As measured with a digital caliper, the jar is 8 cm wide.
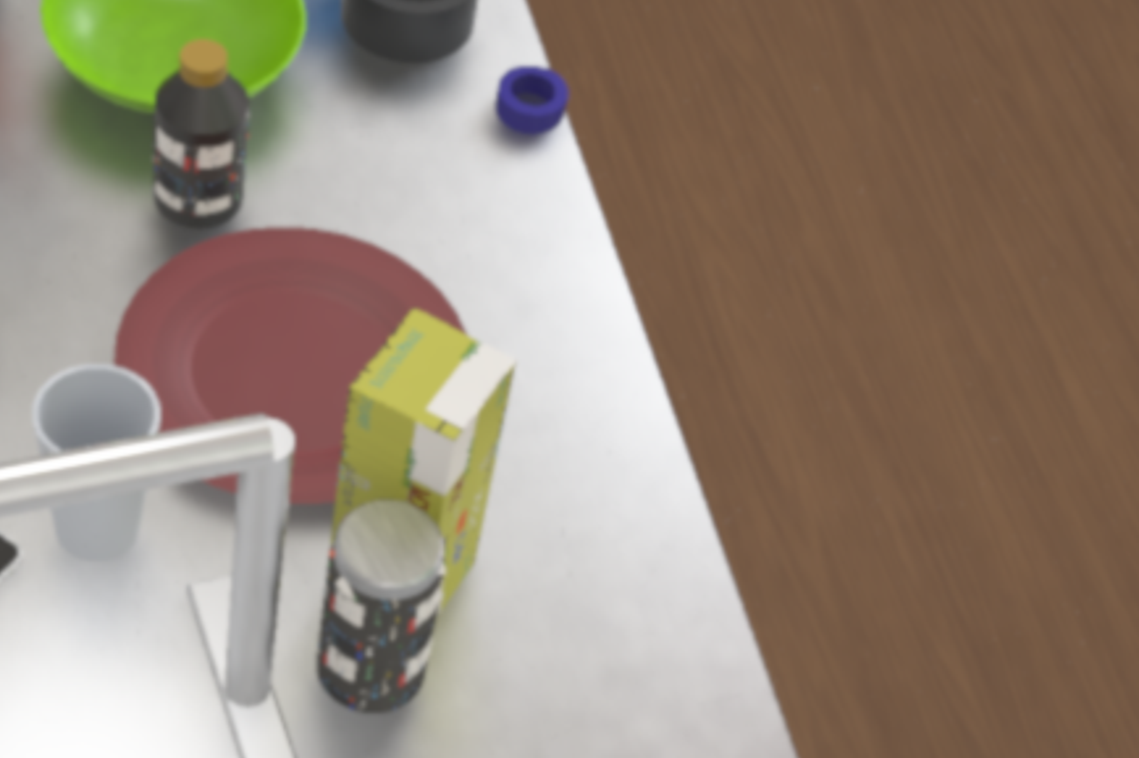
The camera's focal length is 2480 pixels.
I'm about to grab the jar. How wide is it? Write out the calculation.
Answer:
Real span = 8.0 cm (given)
No estimate is needed, so the answer is 8.0 cm.
